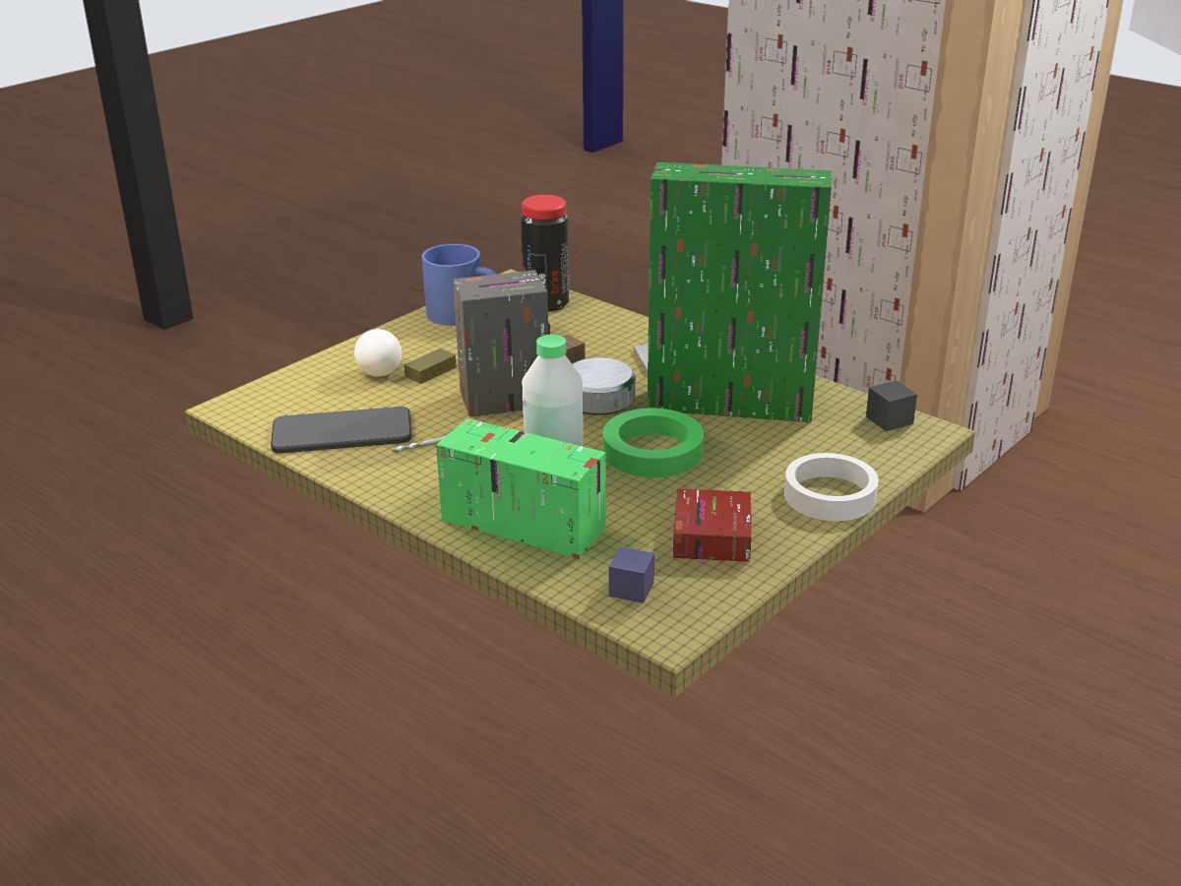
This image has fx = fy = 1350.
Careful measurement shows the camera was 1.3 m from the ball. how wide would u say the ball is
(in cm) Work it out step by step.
Depth: about 130.0 cm (given)
Endpoints: (354, 353), (401, 353)
Span in the image = 401 - 354 = 47 px
Real span = depth * span in the image / focal length = 130.0 * 47 / 1350 = 4.5 cm
